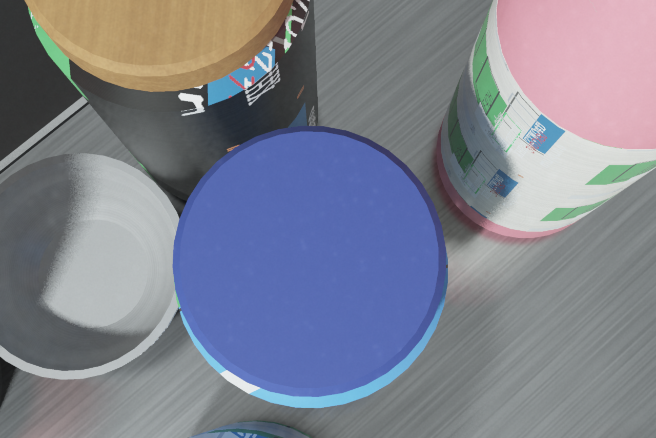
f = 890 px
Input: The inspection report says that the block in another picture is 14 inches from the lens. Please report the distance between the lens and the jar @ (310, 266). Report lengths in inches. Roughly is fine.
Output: about 8 inches
